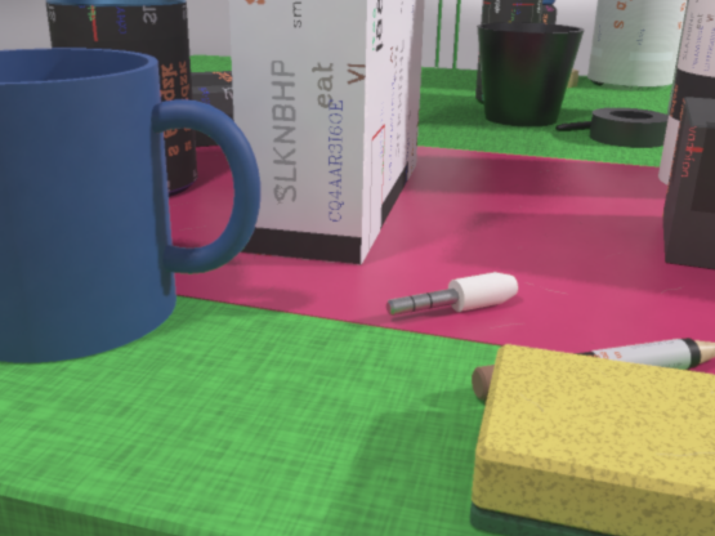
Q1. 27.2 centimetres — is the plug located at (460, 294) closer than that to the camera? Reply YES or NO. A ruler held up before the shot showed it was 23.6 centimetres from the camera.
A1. YES.

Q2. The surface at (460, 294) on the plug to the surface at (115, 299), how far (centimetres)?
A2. About 10.3 centimetres.

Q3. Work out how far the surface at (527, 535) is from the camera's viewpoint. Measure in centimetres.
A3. About 14.8 centimetres.

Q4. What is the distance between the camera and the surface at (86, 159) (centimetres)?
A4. About 19.1 centimetres.

